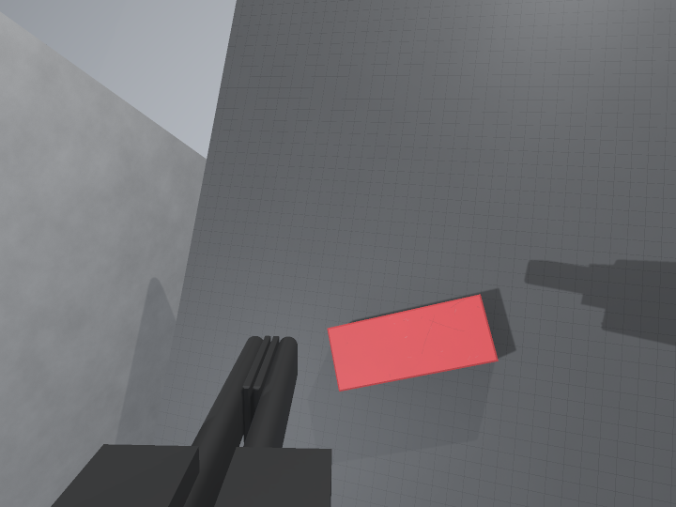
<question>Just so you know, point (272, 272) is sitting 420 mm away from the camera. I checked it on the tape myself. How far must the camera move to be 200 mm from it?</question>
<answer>220 mm</answer>
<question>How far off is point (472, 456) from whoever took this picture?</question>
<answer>353 mm</answer>
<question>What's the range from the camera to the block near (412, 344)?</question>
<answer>346 mm</answer>
